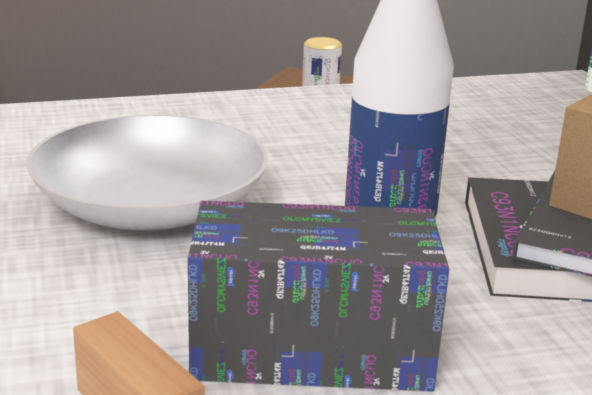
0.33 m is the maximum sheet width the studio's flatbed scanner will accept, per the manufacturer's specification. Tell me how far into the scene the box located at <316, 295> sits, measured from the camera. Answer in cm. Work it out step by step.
Real size ≈ 13.1 cm
Edge pixels: (188, 289), (445, 300)
Size in pixels = √((445 - 188)² + (300 - 289)²) = 257 px
Focal length ≈ 930 px
Distance = focal length · real size / size in pixels = 930 · 13.1 / 257 = 47.4 cm
